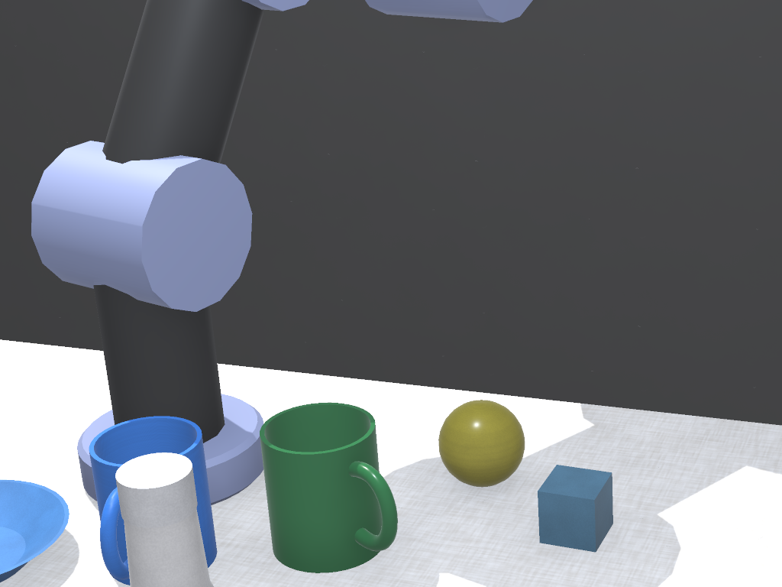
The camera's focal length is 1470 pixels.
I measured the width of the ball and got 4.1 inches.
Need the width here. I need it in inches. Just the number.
4.1
